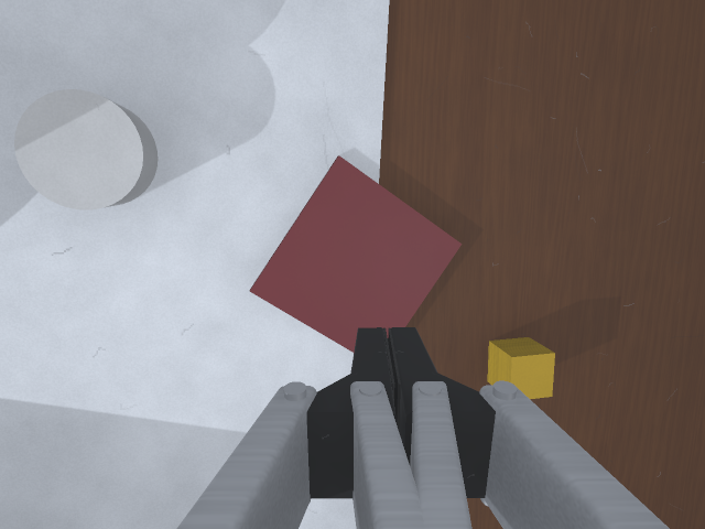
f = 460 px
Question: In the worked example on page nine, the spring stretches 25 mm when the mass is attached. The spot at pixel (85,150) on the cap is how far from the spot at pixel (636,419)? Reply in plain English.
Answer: Close to 295 mm.

